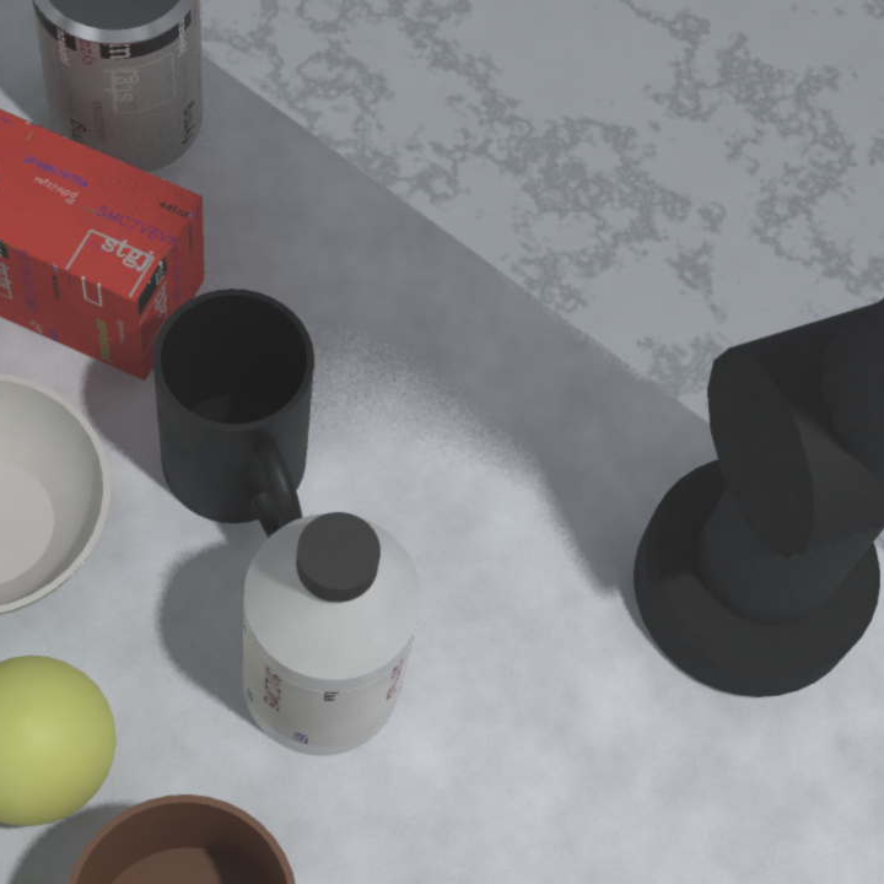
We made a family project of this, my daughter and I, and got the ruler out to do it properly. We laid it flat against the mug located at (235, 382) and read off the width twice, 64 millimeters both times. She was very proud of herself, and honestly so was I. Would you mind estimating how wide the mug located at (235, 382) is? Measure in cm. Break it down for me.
Real size ≈ 6.4 cm (from the question)
No estimate is needed, so the answer is 6.4 cm.
